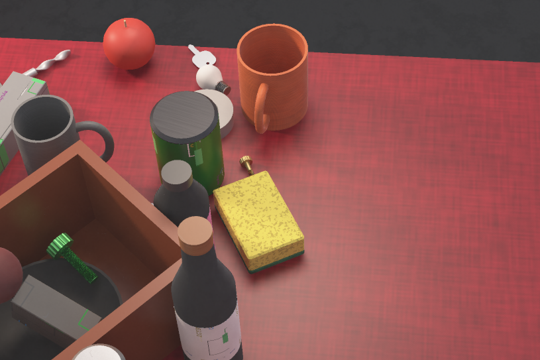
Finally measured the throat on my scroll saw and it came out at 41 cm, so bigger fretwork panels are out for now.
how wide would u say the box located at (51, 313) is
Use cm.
Around 8 cm, I'd say.

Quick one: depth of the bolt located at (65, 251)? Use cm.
Depth: 118 cm.

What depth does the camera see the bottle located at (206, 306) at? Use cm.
Depth: 101 cm.

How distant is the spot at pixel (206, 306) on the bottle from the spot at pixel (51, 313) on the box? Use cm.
Roughly 17 cm in a straight line.

